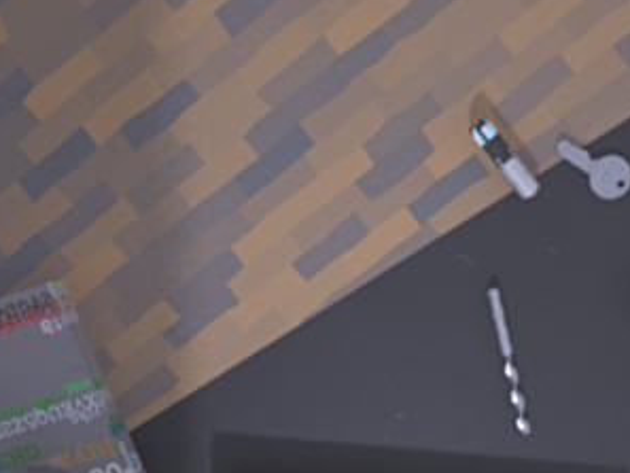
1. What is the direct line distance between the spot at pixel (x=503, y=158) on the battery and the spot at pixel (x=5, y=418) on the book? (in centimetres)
About 28.1 cm.
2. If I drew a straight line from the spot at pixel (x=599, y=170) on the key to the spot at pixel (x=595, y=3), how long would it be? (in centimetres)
About 8 cm.
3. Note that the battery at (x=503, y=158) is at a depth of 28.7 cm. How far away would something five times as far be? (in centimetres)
143.5 cm.
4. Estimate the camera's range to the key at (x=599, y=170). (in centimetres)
About 28.6 cm.
